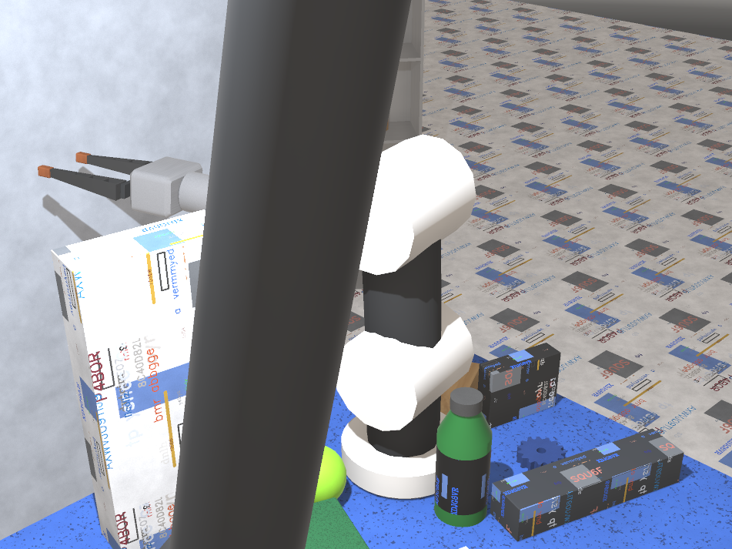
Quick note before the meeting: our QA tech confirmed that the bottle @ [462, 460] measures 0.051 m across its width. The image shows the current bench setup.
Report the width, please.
0.051 m
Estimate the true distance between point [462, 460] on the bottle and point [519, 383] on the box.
about 0.199 m
